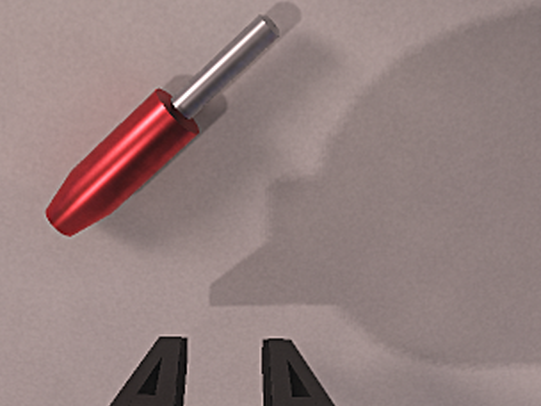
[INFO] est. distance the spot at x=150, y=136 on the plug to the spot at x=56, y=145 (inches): 0.7
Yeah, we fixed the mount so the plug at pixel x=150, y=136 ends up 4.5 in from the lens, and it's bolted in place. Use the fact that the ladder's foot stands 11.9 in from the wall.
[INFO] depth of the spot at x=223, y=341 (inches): 5.6
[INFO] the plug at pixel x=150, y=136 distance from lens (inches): 4.5
